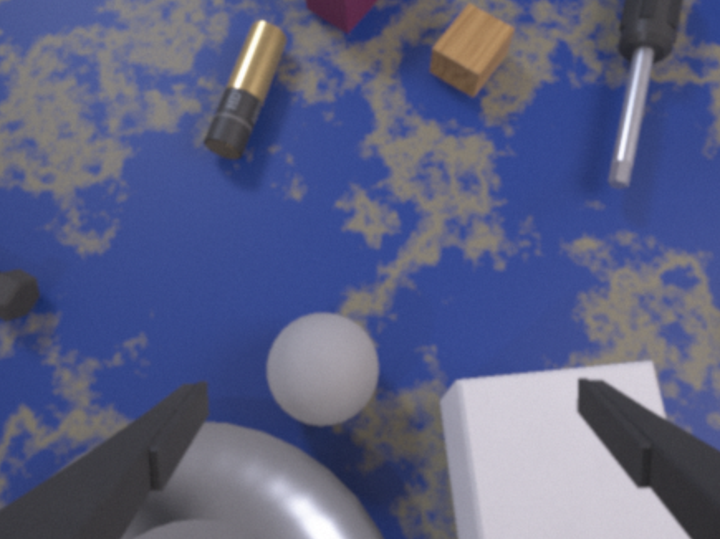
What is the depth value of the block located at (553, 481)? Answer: Roughly 20.2 centimetres.
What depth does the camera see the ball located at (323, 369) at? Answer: Approximately 23.5 centimetres.
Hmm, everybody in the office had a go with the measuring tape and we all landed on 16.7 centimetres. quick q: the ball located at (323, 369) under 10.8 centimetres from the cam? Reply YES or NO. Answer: NO
